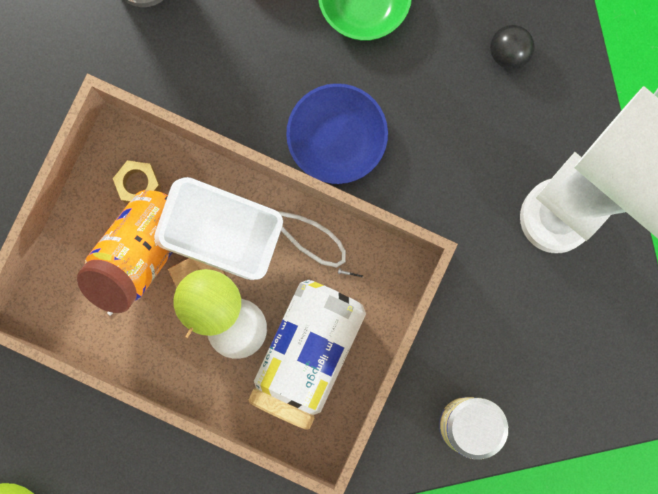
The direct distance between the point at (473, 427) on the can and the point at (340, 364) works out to 0.16 metres.
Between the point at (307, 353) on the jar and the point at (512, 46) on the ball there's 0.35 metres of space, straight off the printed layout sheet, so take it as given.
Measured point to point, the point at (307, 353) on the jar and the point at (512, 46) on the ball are 0.35 metres apart.
